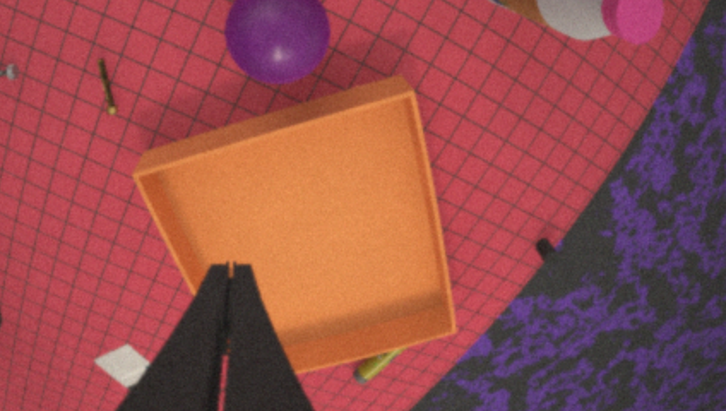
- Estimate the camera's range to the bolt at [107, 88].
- The scene depth at the bolt at [107, 88] is 12.9 inches.
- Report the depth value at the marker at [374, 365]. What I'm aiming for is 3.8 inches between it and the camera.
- In camera coordinates, the marker at [374, 365] has a depth of 19.6 inches.
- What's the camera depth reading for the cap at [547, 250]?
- The distance from the camera to the cap at [547, 250] is 17.8 inches.
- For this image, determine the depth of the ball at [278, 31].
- The ball at [278, 31] has a depth from the camera of 10.7 inches.
